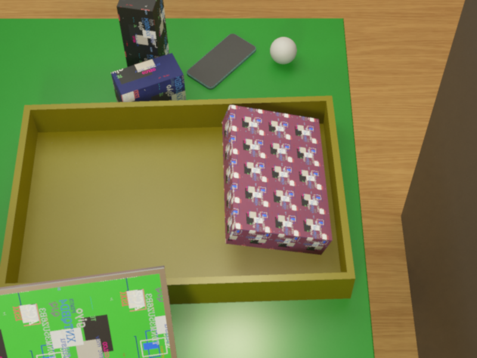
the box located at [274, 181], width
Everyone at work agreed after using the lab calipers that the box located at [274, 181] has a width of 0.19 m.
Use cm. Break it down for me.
Actual size = 19.0 cm, as given
Answer: 19.0 cm
